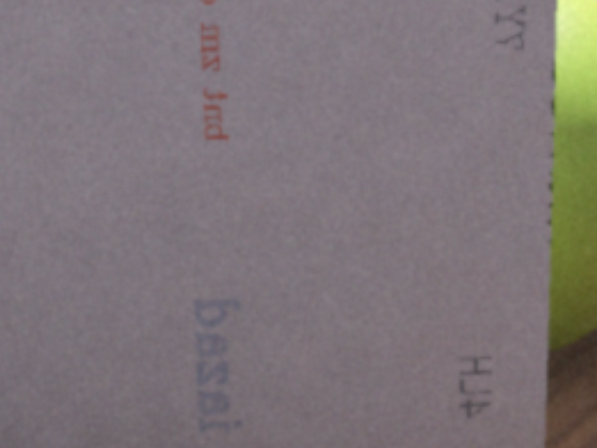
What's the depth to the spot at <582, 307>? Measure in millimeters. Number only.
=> 444
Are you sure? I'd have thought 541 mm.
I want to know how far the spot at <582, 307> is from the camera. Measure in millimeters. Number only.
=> 444
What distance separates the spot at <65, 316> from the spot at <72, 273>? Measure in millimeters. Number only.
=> 6
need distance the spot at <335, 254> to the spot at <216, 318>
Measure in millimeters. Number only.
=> 17
